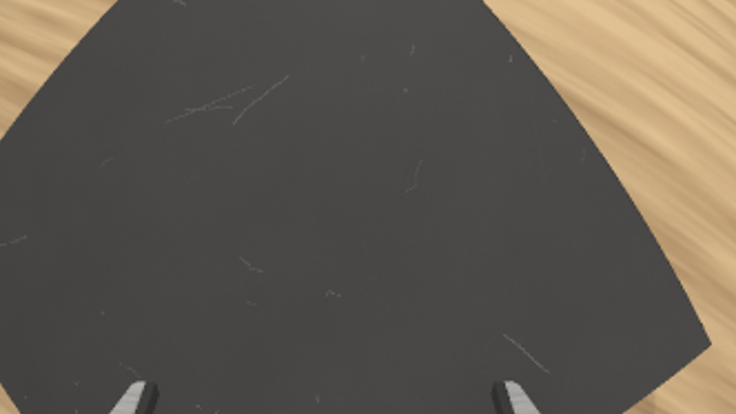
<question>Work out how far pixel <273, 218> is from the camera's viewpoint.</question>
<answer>~11.5 cm</answer>
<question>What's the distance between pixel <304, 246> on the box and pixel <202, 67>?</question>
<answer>~4.8 cm</answer>
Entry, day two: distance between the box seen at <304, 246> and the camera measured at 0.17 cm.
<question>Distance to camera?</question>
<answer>It looks closer to 11.5 cm, so I'd double-check that 0.17 cm.</answer>
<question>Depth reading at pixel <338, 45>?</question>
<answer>~11.1 cm</answer>
